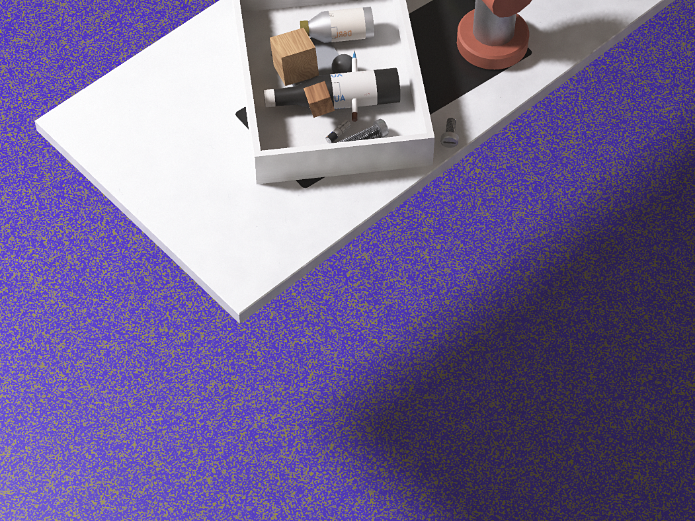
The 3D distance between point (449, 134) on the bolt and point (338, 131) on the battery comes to 0.19 meters.
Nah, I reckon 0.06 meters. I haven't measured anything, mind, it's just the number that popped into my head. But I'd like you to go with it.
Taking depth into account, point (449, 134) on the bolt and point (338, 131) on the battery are 0.19 meters apart.
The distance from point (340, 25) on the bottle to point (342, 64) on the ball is 0.08 meters.
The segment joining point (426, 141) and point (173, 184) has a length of 0.43 meters.
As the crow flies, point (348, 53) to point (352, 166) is 0.27 meters.
